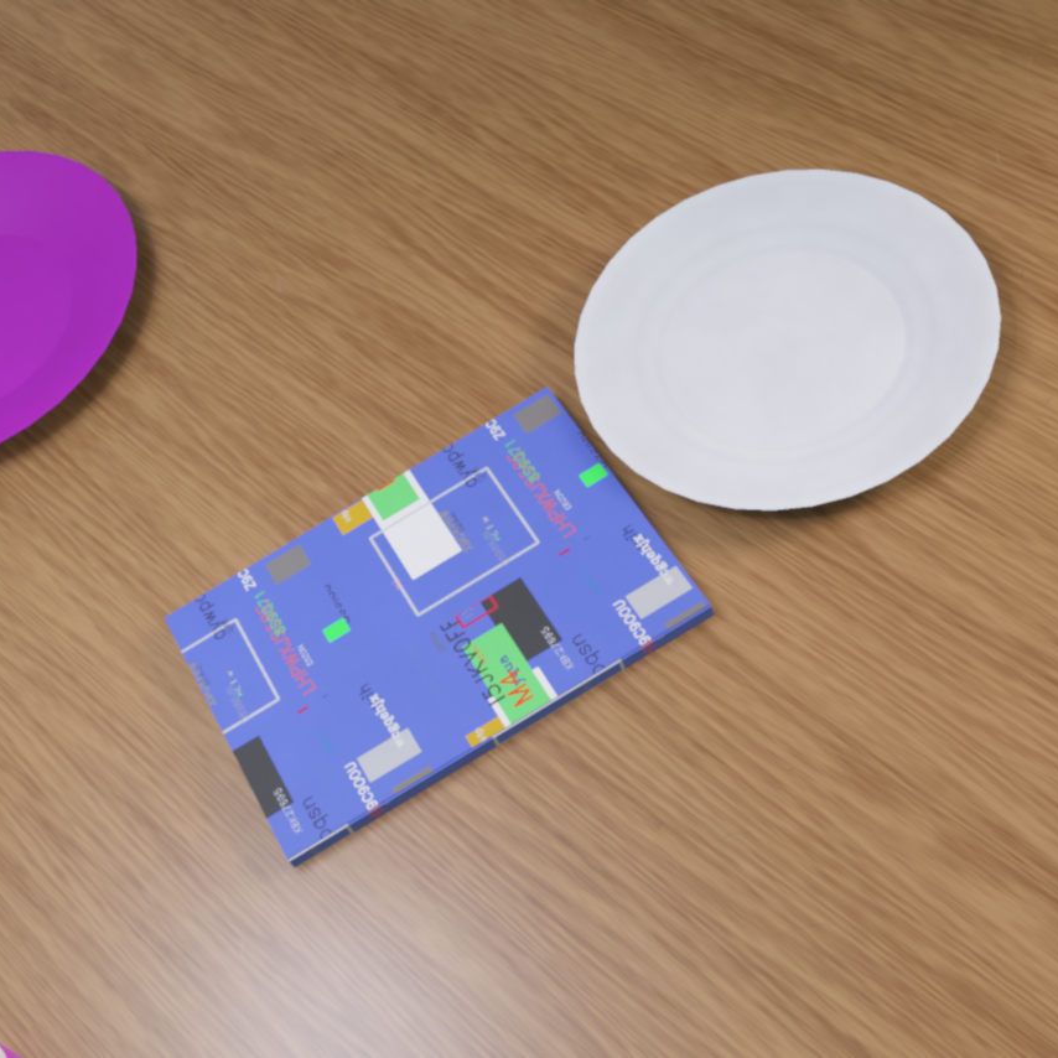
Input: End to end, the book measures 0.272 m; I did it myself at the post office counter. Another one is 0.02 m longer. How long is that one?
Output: 0.292 m.
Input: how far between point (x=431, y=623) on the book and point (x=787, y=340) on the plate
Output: 0.273 m.
